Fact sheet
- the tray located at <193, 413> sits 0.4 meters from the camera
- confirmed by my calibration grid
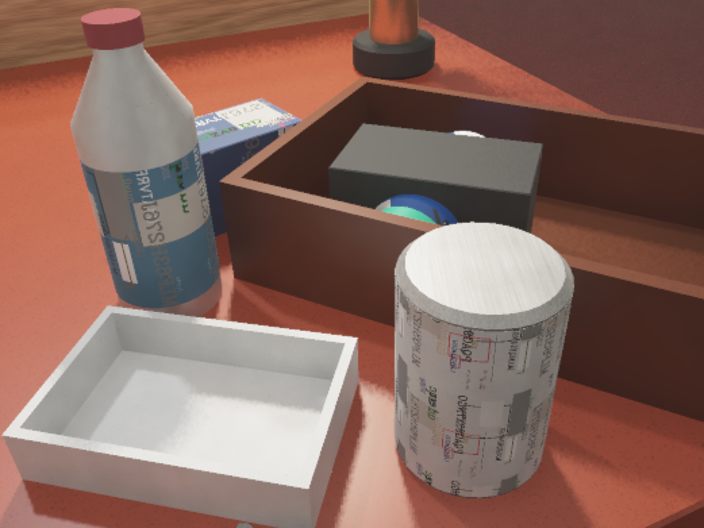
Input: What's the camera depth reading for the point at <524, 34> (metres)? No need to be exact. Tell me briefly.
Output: Depth: 3.58 meters.
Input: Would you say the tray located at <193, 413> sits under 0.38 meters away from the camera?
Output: No
